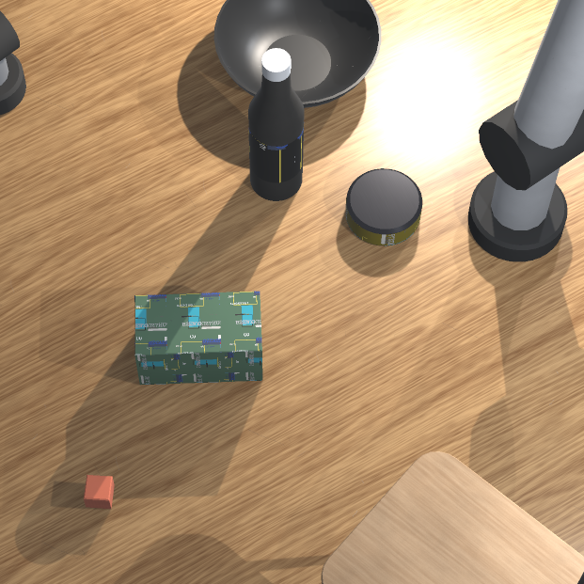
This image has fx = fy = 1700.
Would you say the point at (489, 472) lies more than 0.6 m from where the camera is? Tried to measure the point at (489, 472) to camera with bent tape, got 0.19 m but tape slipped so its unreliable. yes
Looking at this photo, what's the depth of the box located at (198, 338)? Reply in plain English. Looks like 1.77 m.
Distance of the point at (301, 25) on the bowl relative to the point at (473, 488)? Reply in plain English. My estimate is 0.72 m.
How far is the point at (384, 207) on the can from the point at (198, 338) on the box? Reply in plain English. About 0.27 m.
